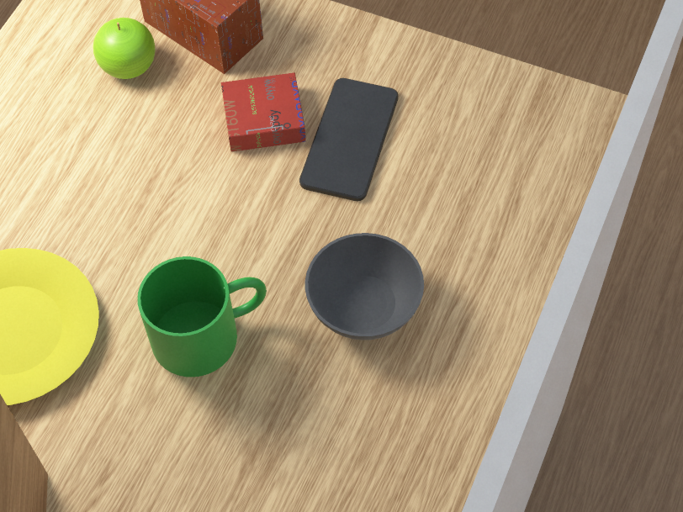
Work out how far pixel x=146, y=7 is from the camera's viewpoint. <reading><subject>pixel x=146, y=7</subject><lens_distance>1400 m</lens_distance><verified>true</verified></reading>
That 1400 m doesn't fit this picture. I'd estimate 1435 mm.
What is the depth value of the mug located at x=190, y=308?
Approx. 1267 mm.
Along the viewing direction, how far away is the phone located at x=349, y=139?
Approx. 1364 mm.
